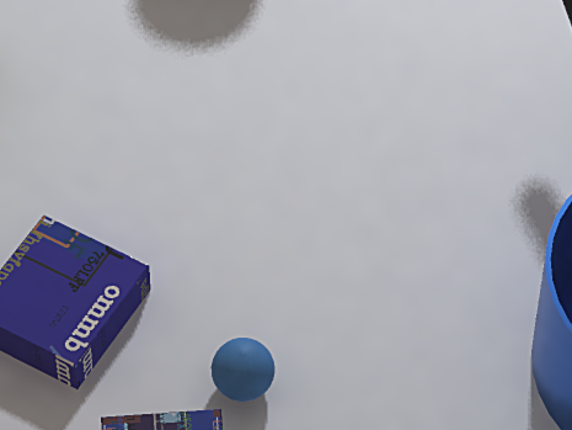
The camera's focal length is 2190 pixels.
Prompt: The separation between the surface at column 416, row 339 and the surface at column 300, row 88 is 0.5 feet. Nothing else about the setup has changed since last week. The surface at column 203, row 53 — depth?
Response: Approximately 3.5 feet.

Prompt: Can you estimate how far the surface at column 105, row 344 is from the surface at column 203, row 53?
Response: Approximately 0.6 feet.

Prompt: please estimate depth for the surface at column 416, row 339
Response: Approximately 3.2 feet.

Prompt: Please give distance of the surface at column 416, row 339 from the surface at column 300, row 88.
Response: 0.5 feet.

